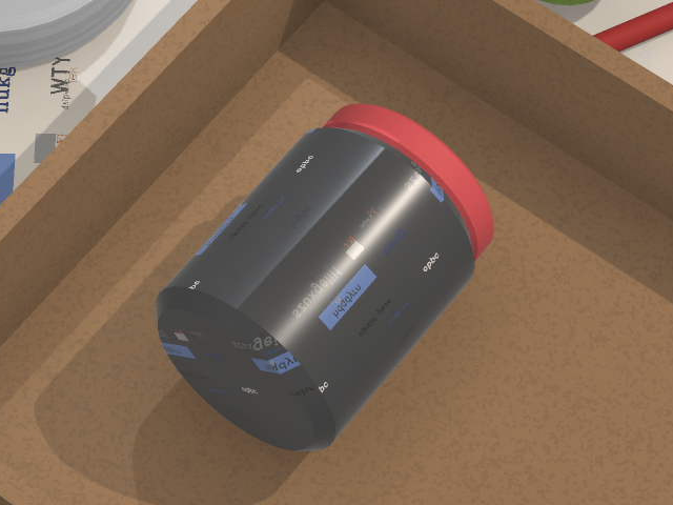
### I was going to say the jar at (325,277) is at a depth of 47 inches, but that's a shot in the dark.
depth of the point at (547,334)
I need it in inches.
44.4 inches

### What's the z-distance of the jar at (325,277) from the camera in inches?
40.9 inches

